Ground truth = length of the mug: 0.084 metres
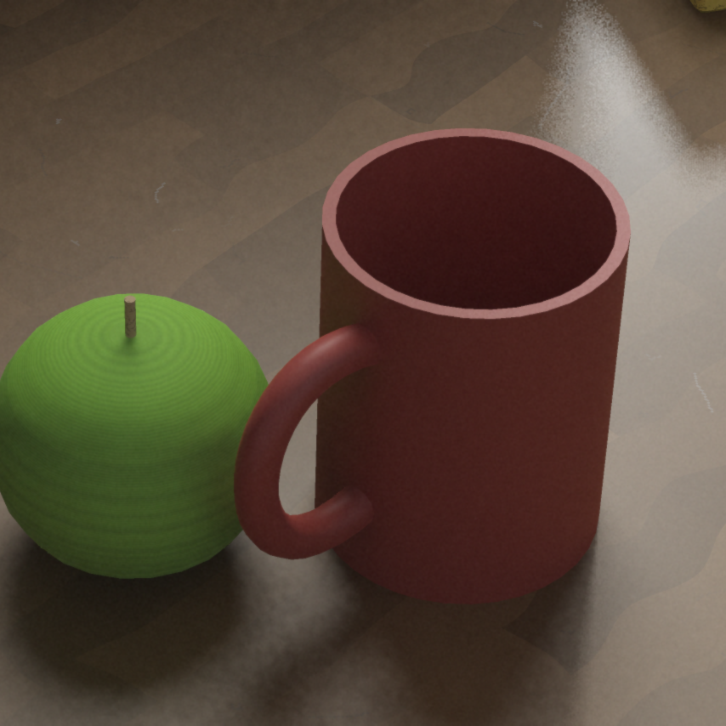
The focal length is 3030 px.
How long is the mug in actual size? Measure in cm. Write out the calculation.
Actual span = 8.4 cm (as stated)
So the length is 8.4 cm.
